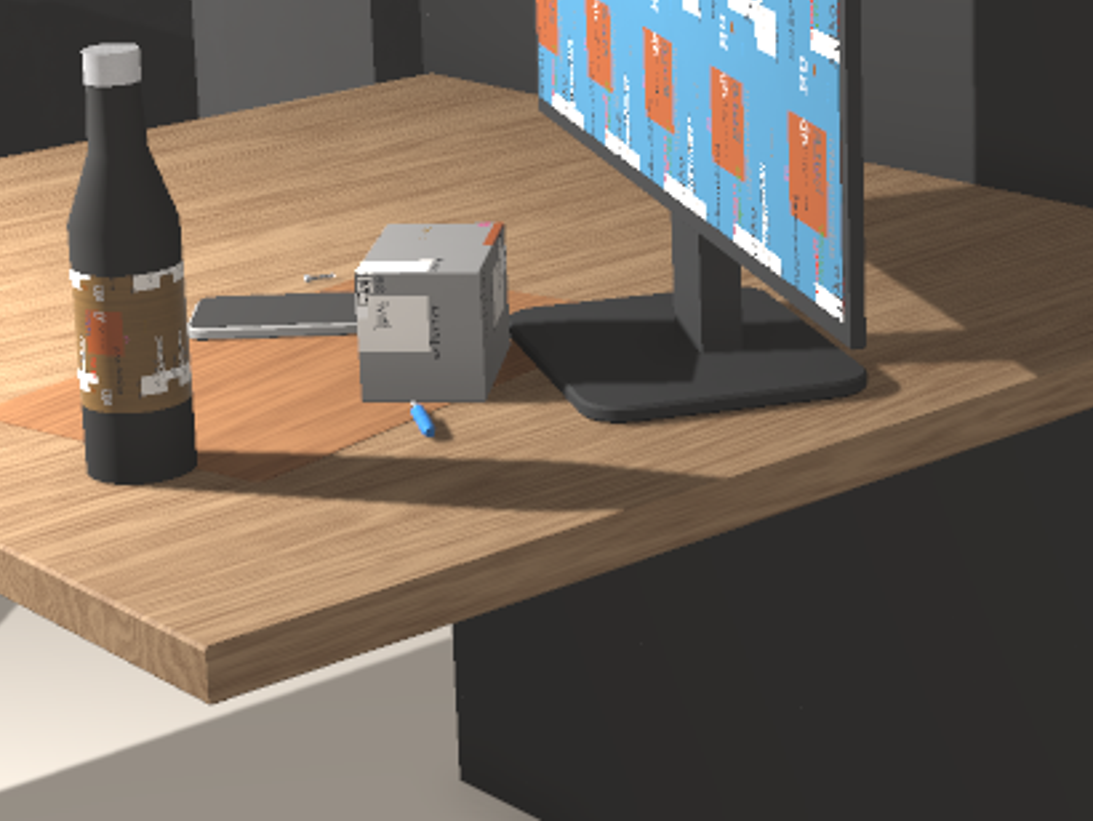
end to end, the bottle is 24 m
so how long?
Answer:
Roughly 24 cm. The 24 m figure must have the wrong number or unit.
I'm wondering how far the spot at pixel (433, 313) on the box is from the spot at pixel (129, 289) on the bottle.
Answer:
~20 cm
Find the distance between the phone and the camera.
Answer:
~185 cm
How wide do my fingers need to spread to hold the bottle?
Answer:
~6 cm
